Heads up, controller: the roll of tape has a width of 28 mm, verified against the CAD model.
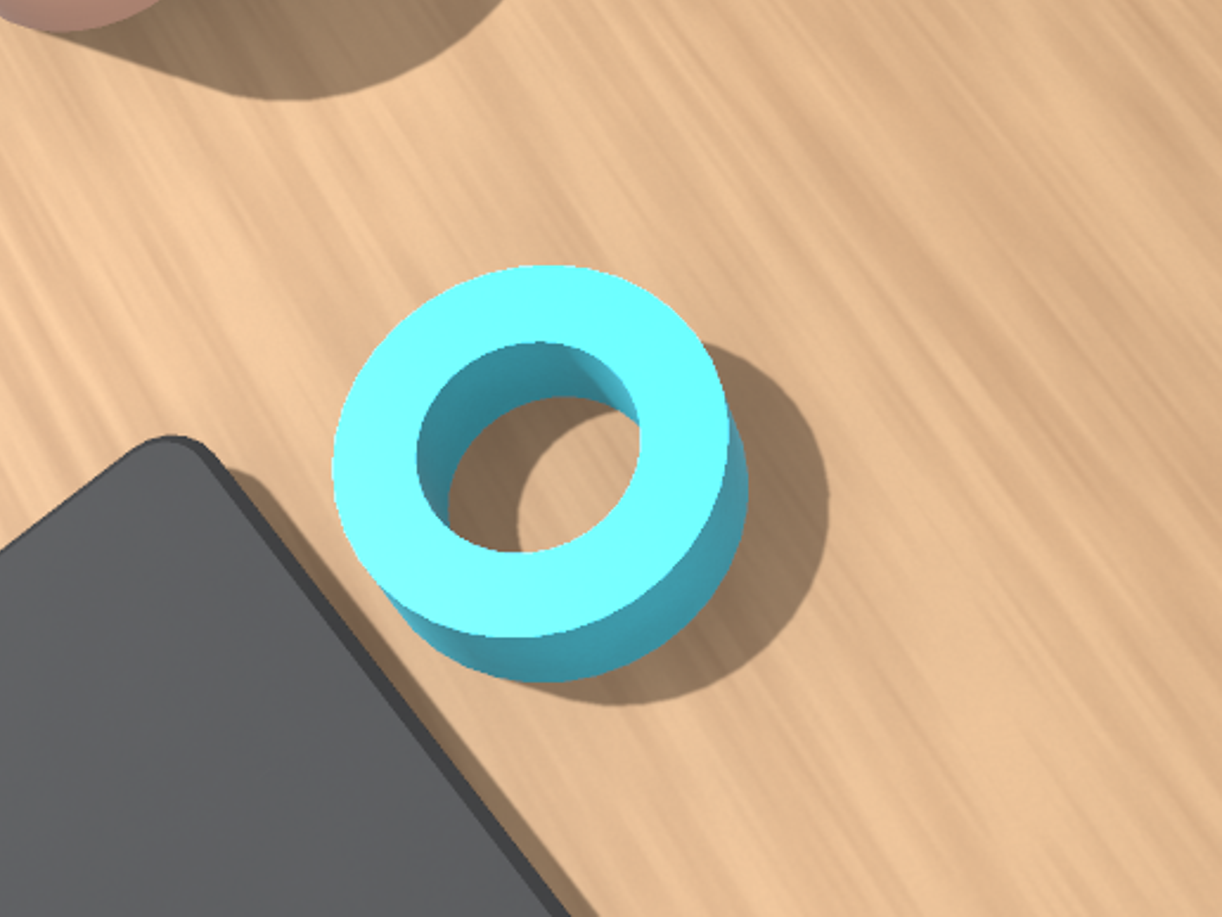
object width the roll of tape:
28 mm
